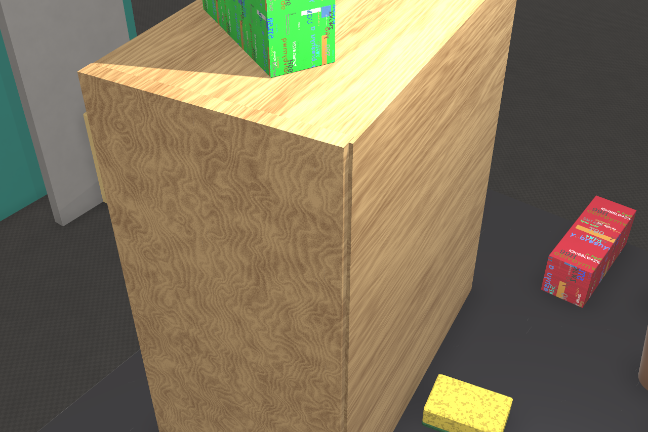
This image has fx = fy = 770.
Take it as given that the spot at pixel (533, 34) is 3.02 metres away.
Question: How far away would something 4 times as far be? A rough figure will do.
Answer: 12.08 metres

